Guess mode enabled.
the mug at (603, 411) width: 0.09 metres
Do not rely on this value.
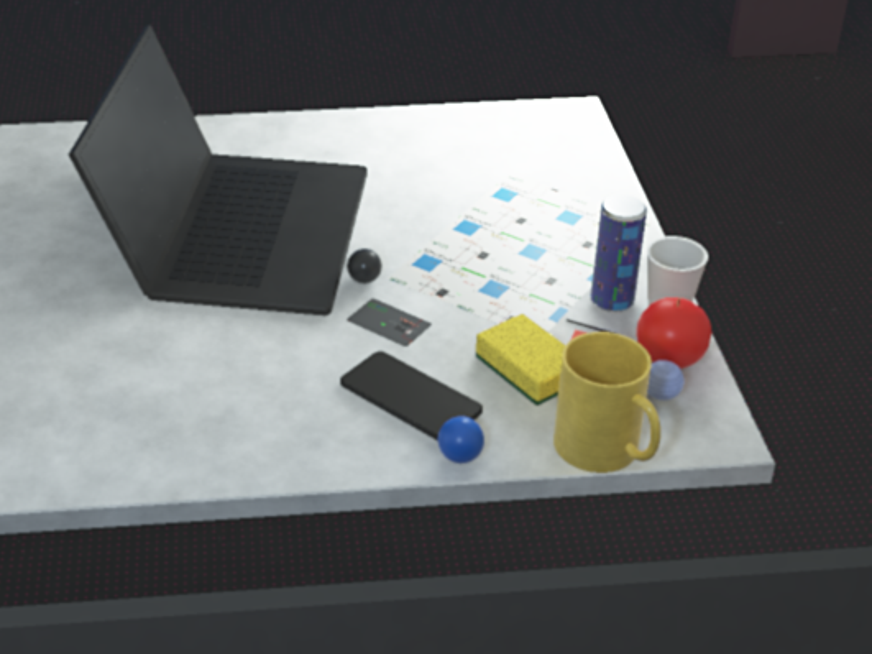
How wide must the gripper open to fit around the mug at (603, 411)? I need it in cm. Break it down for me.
Distance ≈ 141.8 cm
Endpoints: (557, 402), (649, 402)
Size in the image = 649 - 557 = 92 px
Focal length ≈ 1430 px
Real size = distance * size in the image / focal length = 141.8 * 92 / 1430 = 9.1 cm
